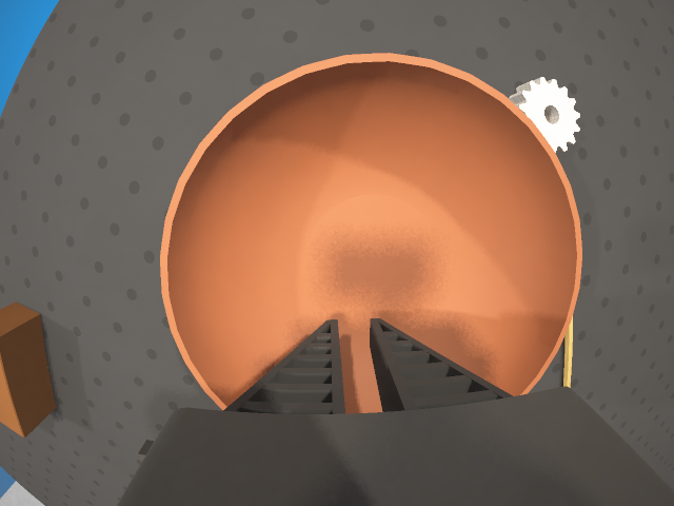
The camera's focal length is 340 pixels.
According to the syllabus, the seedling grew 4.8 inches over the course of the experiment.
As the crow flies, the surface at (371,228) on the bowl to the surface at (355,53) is 3.2 inches.
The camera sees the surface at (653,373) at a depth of 7.2 inches.
